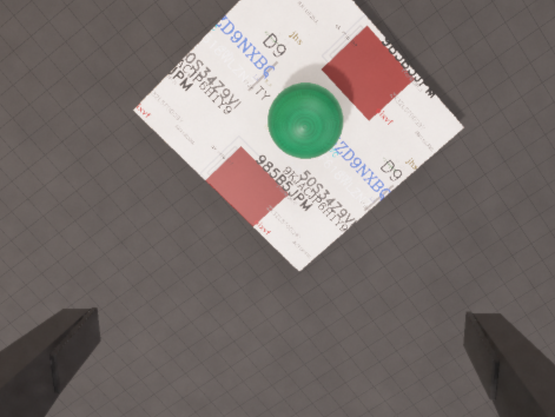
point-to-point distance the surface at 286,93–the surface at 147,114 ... 145 millimetres
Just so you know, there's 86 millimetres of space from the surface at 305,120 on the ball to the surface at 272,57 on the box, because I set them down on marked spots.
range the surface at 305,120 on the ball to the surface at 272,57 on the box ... 86 millimetres
